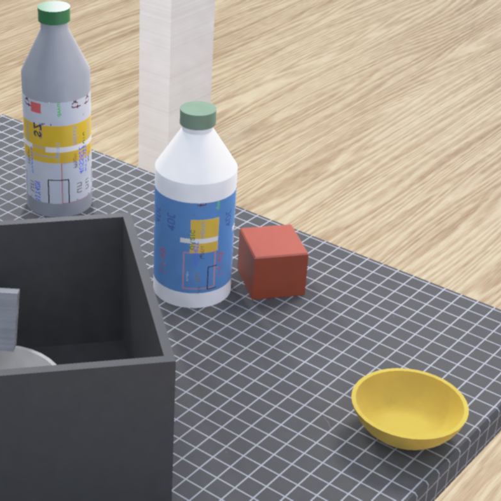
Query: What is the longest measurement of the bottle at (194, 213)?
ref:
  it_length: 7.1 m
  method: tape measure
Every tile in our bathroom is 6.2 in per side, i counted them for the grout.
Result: I think there's been a mix-up: it looks like 7.1 in, not 7.1 m.
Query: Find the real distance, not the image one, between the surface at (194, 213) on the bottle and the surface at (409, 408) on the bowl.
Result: Approximately 9.2 in
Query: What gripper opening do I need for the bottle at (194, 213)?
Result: Approximately 2.6 in
